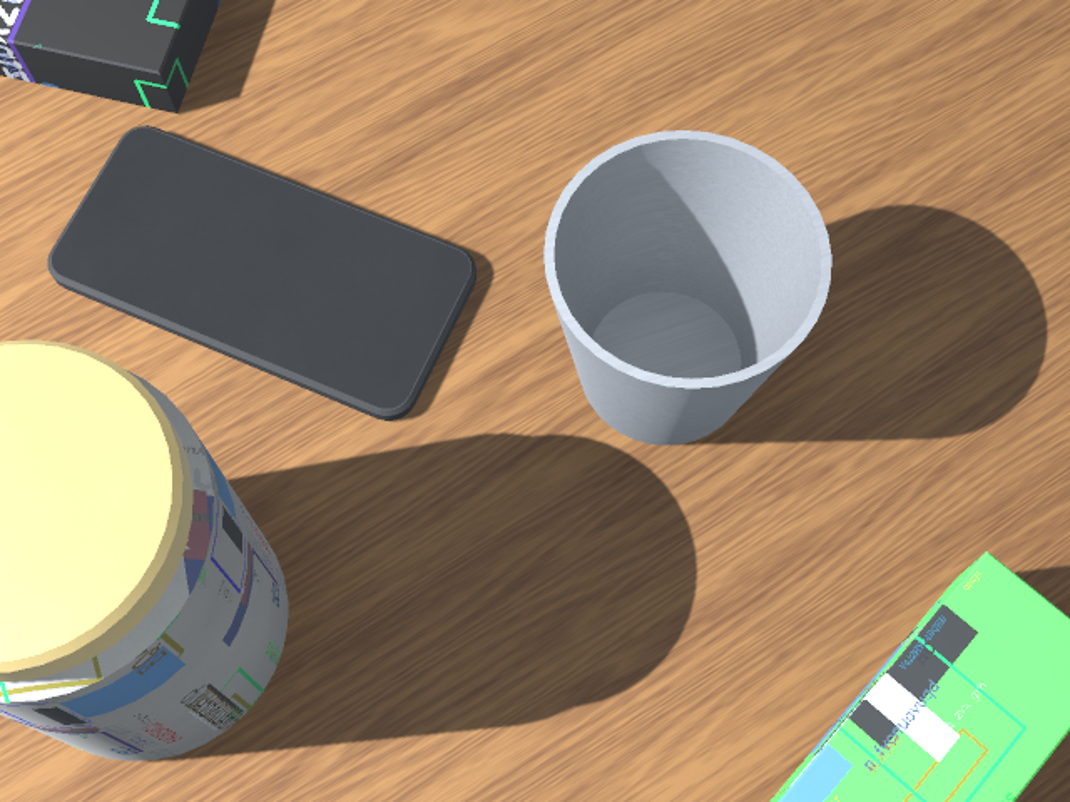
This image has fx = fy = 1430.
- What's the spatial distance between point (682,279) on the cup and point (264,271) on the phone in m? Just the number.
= 0.147
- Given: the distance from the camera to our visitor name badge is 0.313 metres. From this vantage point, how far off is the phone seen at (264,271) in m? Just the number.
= 0.507
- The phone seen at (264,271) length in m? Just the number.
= 0.144
